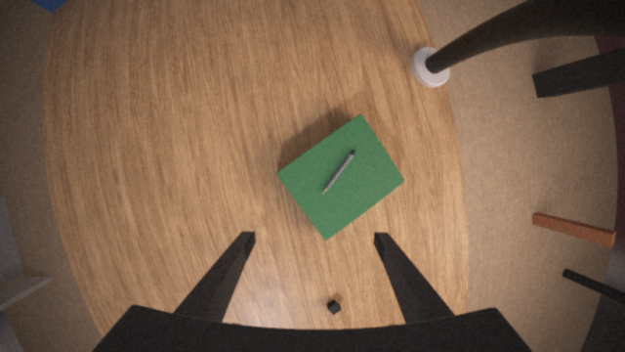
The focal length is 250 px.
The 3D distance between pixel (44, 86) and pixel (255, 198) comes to 715 mm.
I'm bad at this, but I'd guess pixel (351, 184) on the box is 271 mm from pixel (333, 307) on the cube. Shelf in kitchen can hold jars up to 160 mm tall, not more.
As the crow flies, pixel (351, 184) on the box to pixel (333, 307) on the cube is 259 mm.
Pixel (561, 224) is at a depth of 1249 mm.
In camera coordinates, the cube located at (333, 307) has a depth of 474 mm.
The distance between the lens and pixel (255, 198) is 468 mm.
